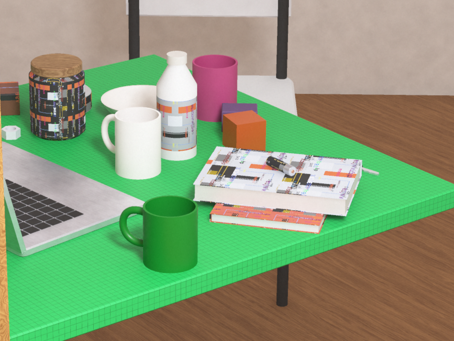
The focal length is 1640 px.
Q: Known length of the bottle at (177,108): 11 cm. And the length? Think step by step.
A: Actual span ~ 11.0 cm (from the question)
There's nothing to calculate: the length is 11.0 cm.
